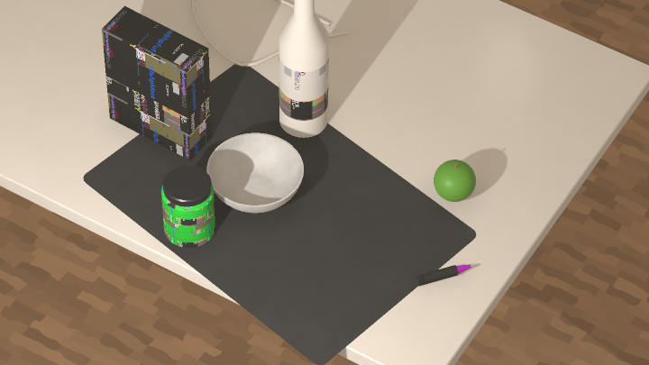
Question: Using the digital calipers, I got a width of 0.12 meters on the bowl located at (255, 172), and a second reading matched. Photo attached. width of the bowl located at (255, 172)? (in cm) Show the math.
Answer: Physical size = 12.0 cm, as given
No estimate is needed, so the answer is 12.0 cm.
